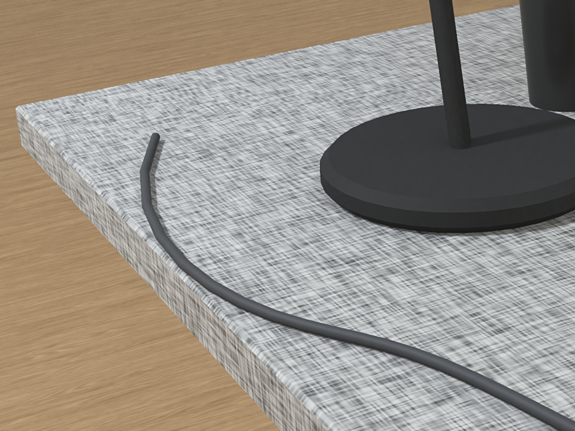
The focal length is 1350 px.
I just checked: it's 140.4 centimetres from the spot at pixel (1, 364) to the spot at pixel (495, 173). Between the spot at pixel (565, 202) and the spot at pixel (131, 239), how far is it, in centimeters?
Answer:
20.5
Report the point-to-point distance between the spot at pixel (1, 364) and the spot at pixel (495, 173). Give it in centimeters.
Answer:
140.4
